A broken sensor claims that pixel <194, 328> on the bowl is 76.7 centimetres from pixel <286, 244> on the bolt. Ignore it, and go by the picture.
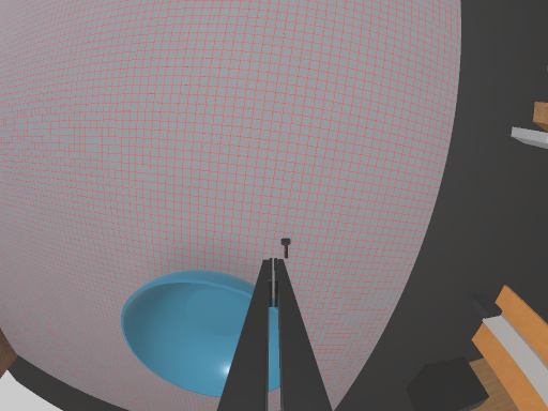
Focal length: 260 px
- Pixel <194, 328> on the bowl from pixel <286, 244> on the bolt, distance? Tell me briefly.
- Somewhere around 16.6 centimetres.
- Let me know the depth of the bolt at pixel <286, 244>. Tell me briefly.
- About 23.8 centimetres from the camera.
